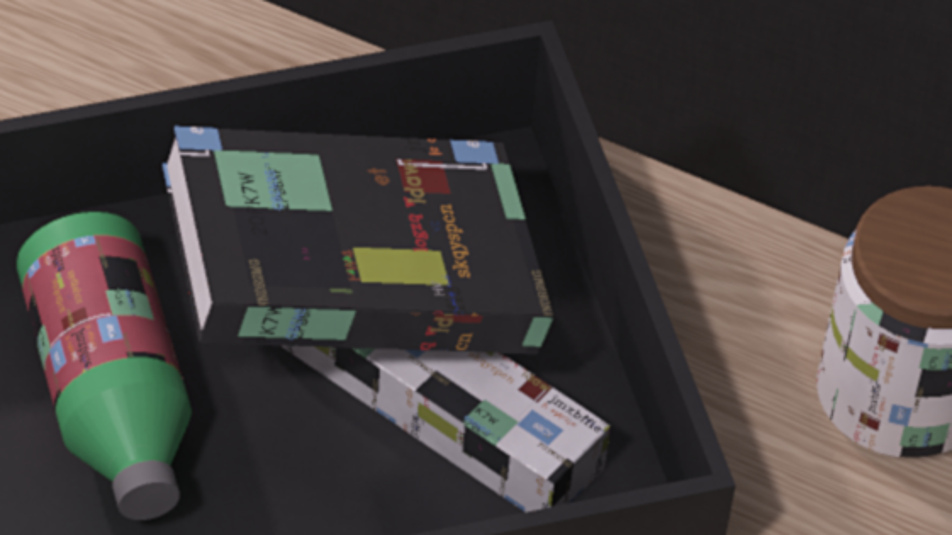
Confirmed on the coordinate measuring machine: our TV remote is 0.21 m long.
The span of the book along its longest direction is 0.17 m.
